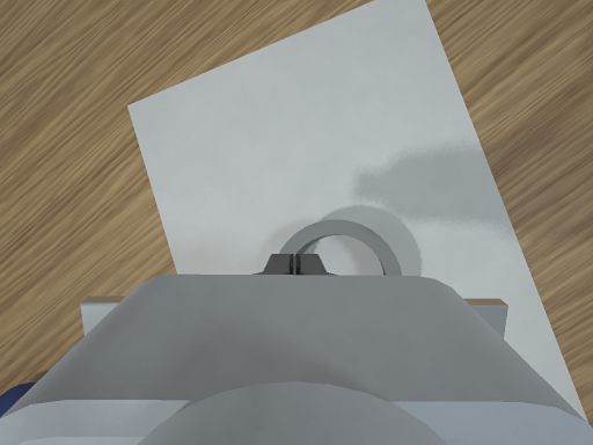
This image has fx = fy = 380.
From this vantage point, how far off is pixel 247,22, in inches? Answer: 14 inches
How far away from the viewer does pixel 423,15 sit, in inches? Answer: 13 inches
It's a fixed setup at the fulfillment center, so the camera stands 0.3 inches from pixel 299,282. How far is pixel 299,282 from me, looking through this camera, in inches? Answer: It looks closer to 4 inches, so I'd double-check that 0.3 inches.
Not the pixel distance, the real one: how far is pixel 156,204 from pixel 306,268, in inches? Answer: 10 inches
